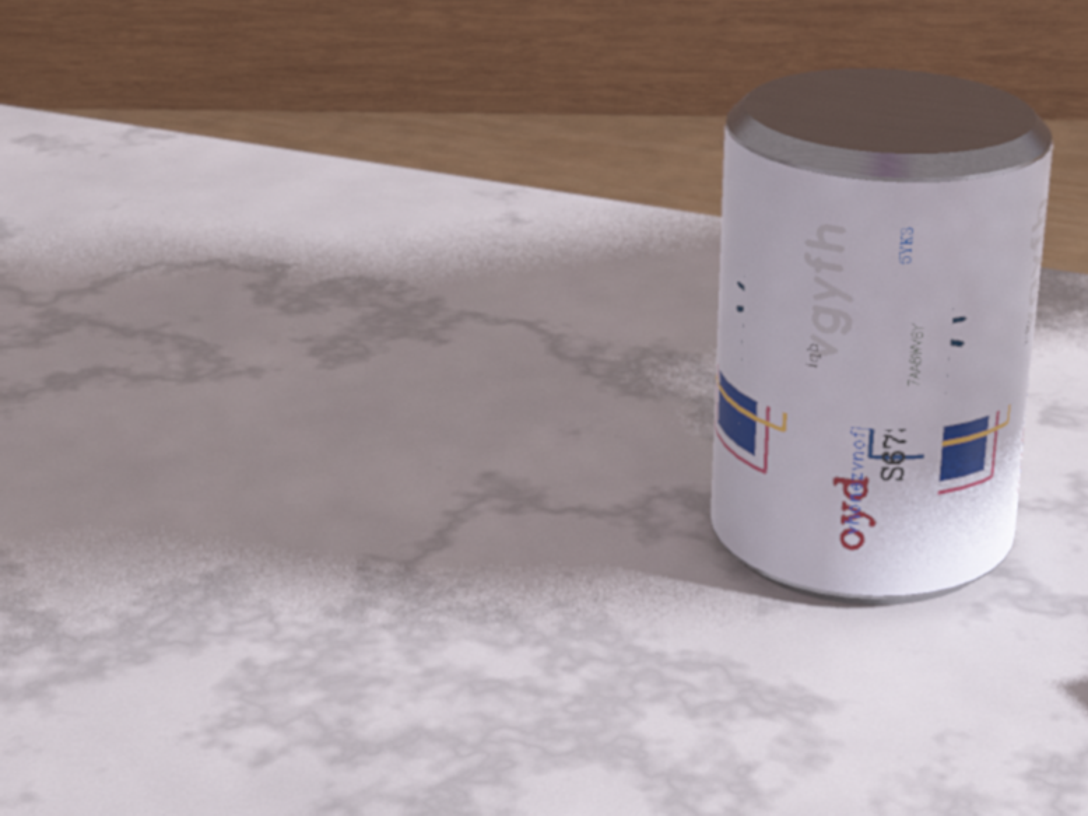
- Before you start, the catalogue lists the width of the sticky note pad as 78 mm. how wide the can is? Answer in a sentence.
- Edge to edge, the can spans 72 mm.
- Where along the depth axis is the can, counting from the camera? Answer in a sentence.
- The depth of the can is 460 mm.
